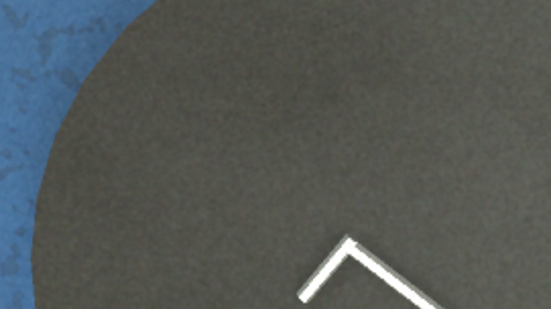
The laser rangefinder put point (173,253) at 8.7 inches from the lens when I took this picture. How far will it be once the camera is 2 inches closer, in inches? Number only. 6.7
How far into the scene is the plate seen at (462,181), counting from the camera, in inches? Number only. 8
